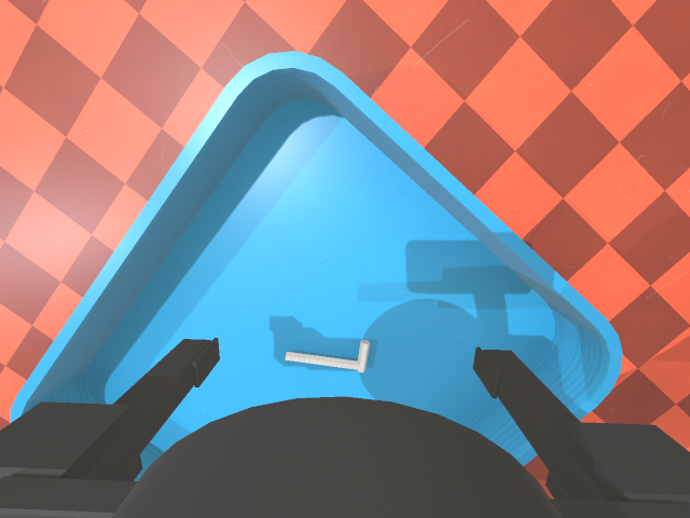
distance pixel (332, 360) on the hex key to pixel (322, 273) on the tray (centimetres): 5
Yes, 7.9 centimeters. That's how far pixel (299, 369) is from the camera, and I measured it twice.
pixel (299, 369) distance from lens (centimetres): 7.9
